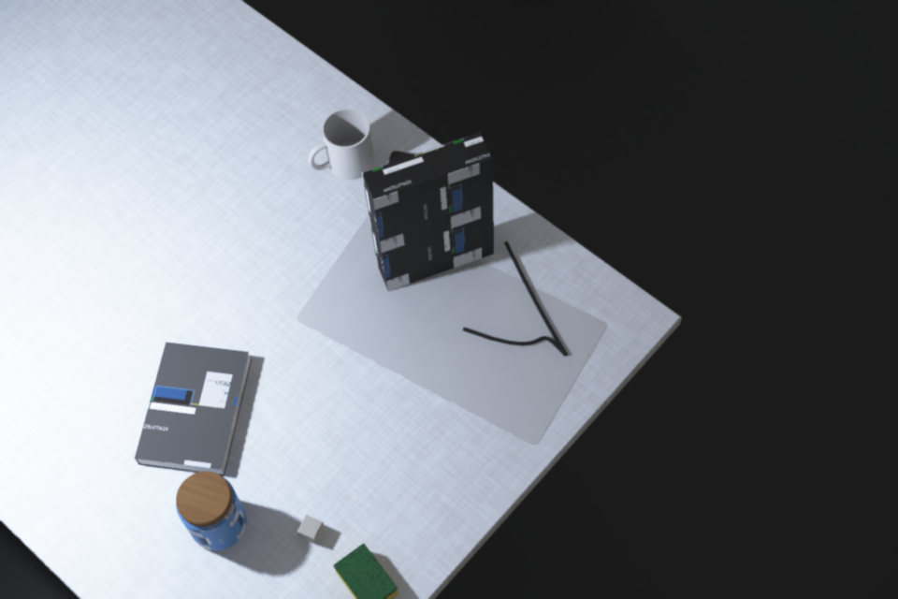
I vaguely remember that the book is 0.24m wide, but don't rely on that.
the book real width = 0.14m.
